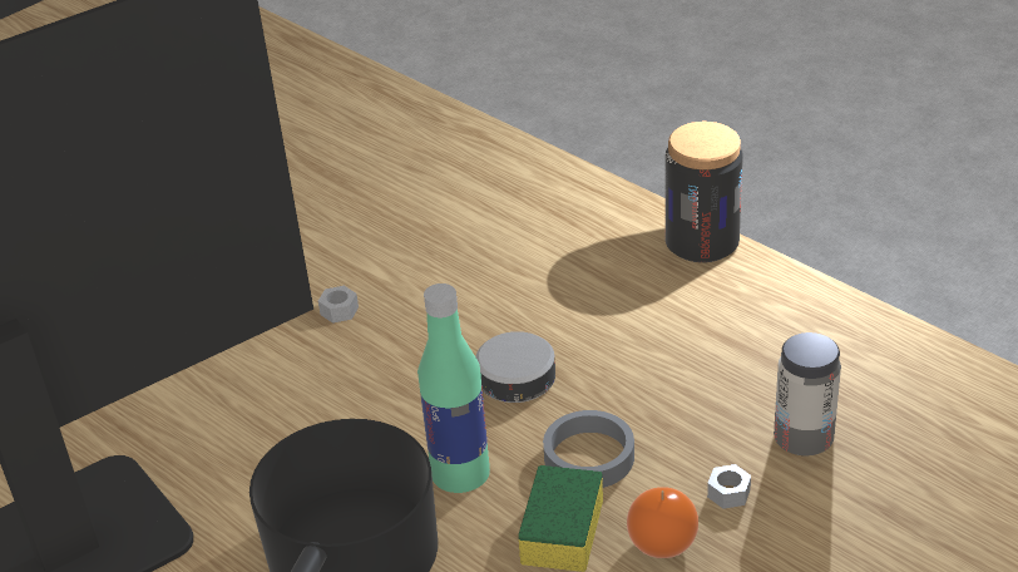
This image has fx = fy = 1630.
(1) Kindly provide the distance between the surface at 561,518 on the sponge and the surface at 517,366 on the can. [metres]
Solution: 0.24 metres
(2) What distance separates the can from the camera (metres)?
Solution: 1.72 metres
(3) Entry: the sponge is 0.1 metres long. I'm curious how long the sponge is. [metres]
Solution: 0.1 metres
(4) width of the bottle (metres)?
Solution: 0.06 metres
